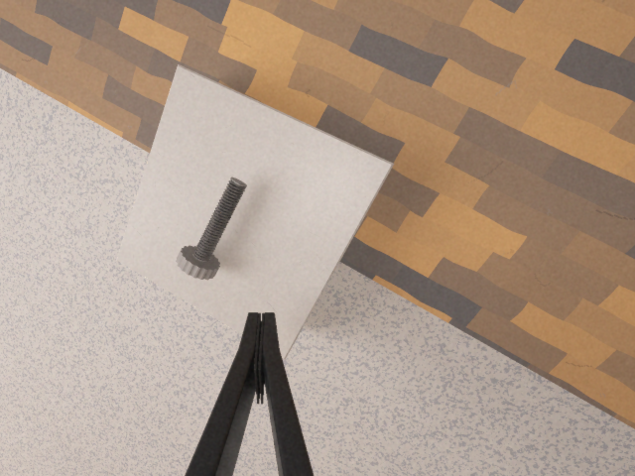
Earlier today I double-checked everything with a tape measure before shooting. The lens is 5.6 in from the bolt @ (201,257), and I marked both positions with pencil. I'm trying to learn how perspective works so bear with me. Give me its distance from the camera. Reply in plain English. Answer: The bolt @ (201,257) has a depth from the camera of 5.6 in.
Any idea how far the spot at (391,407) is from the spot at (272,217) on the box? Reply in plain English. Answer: Taking depth into account, the spot at (272,217) on the box and the spot at (391,407) are 5.8 in apart.
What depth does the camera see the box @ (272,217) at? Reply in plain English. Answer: The box @ (272,217) sits 5.8 in from the camera.
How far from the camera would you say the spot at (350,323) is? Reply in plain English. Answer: The spot at (350,323) is at a depth of 7.7 in.
